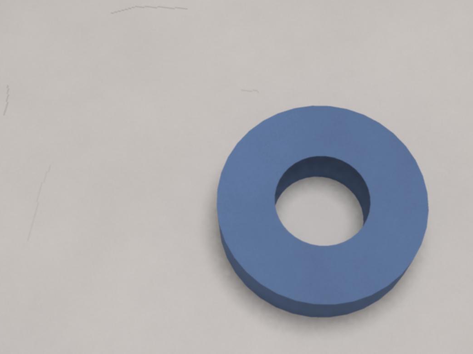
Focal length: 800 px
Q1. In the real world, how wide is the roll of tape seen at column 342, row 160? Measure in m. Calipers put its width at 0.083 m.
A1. 0.083

